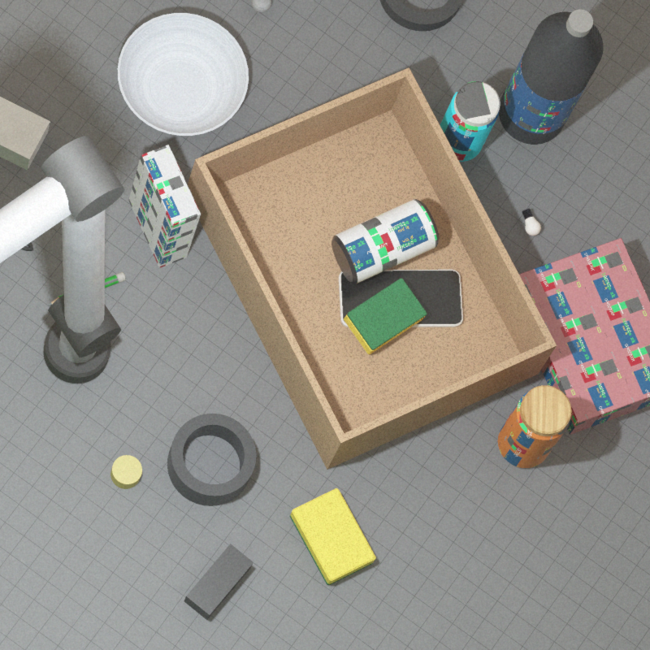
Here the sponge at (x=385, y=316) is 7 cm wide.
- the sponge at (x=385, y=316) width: 7 cm.
